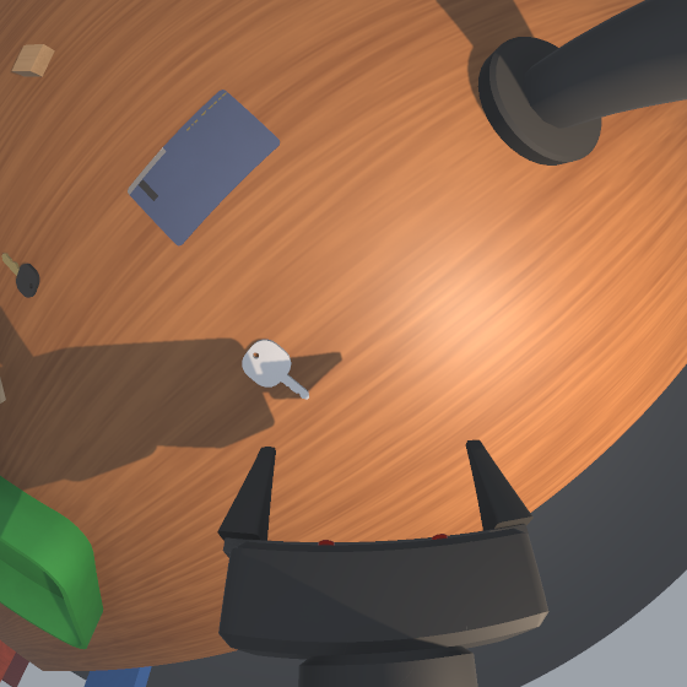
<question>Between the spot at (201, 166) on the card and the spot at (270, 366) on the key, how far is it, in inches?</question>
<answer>about 5 inches</answer>
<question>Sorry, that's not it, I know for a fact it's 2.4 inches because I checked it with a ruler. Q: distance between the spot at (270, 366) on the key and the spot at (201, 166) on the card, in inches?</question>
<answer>2.4 inches</answer>
